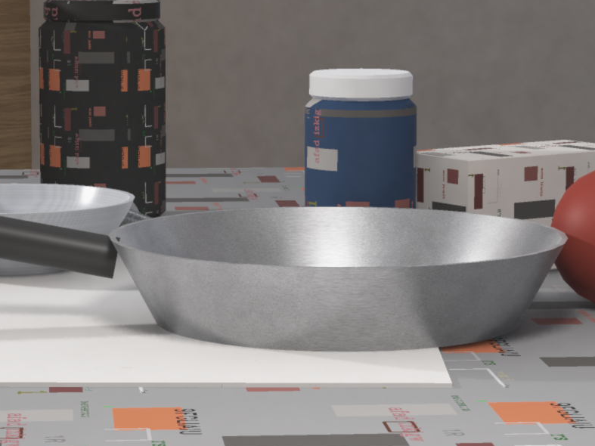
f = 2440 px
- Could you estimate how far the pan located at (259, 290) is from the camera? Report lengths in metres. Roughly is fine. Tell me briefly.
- 1.18 m.
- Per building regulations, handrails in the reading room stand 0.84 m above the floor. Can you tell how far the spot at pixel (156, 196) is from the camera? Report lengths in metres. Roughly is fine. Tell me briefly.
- 1.68 m.
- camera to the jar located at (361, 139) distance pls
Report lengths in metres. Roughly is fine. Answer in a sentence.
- The camera is 1.41 m from the jar located at (361, 139).
